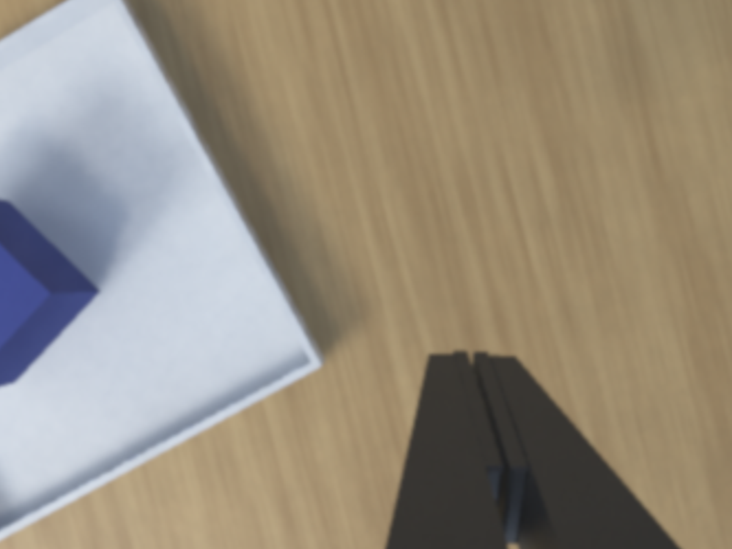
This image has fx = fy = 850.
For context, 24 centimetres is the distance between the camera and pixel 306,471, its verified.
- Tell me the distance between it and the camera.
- 24 centimetres
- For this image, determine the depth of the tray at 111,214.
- ~23.8 centimetres
